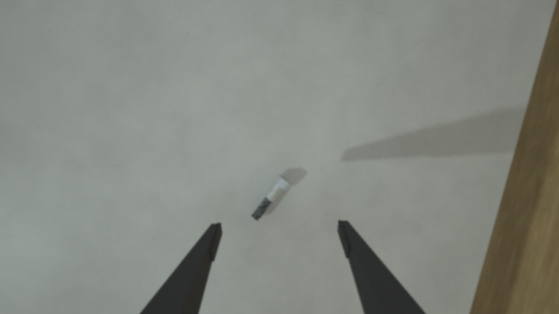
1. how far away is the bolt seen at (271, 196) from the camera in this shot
Depth: 7.9 inches.
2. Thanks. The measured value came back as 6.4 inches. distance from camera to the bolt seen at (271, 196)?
The stated value is 6.4 inches.
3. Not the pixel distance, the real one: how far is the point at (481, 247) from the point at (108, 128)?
I get 11 inches.
